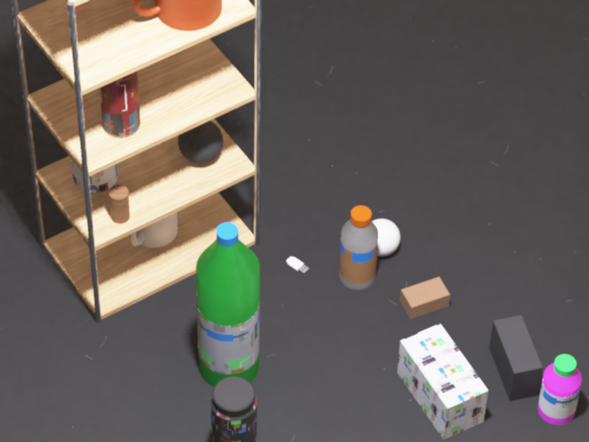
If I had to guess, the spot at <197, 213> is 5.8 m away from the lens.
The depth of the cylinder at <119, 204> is 3.1 m.
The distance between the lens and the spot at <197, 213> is 3.3 m.
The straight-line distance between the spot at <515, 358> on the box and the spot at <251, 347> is 0.4 m.
